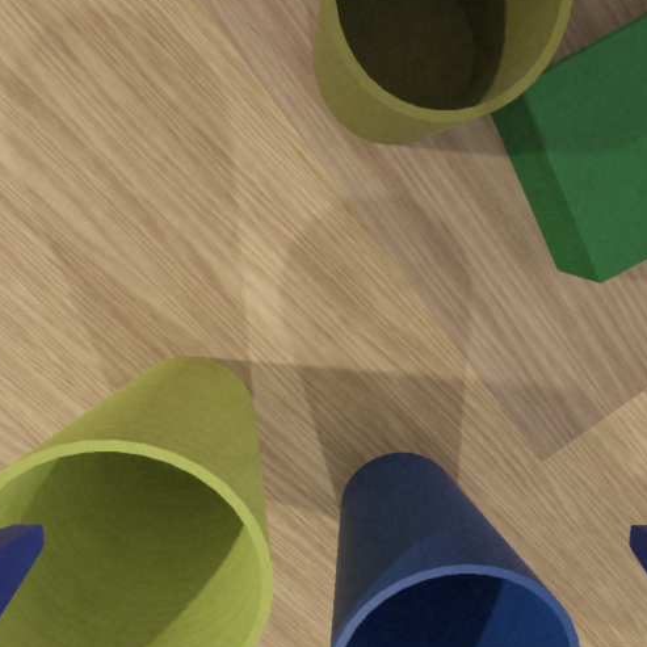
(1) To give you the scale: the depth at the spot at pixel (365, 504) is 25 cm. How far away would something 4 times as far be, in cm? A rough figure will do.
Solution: 100 cm.
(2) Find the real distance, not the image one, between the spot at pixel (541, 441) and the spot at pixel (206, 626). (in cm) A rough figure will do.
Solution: Approximately 19 cm.
